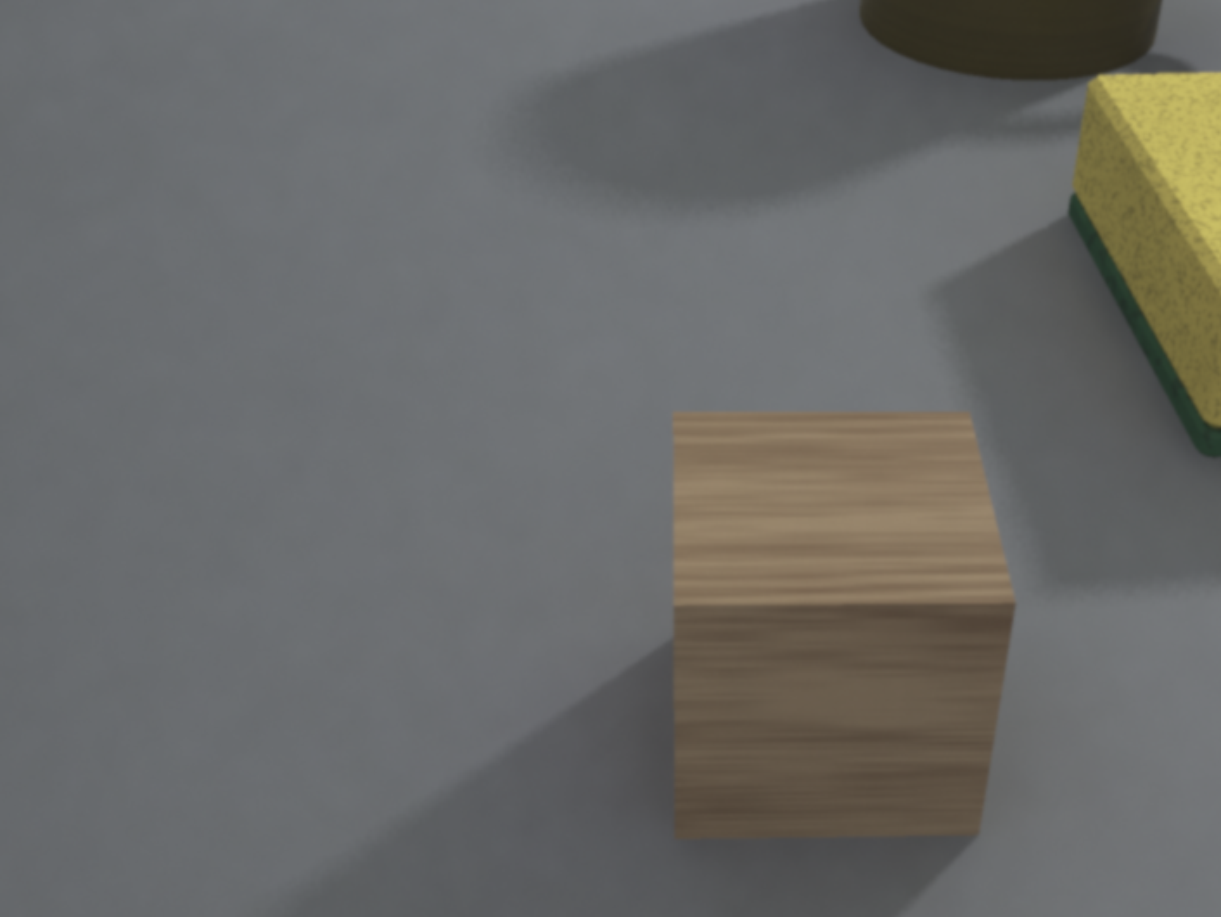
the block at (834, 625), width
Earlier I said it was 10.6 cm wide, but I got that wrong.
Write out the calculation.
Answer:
Depth ~ 22.3 cm
Endpoints: (673, 625), (1010, 625)
Apparent size = 1010 - 673 = 337 px
Focal length ~ 1710 px
Actual size = depth * apparent size / focal length = 22.3 * 337 / 1710 = 4.4 cm
